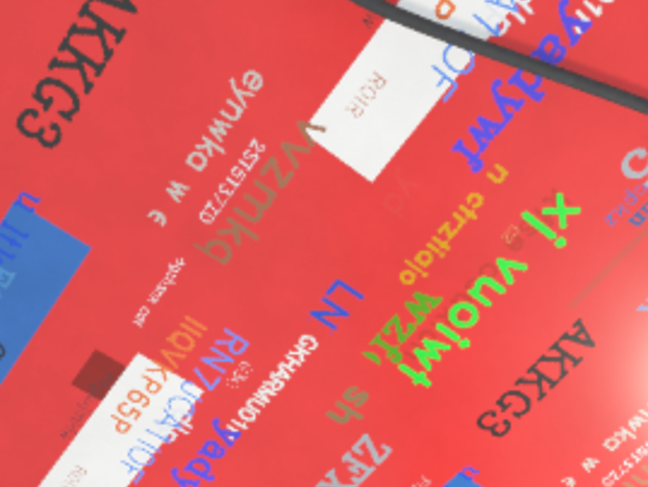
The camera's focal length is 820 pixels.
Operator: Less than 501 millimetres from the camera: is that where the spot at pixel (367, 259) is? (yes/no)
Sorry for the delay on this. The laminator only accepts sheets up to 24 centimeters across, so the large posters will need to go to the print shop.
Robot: yes
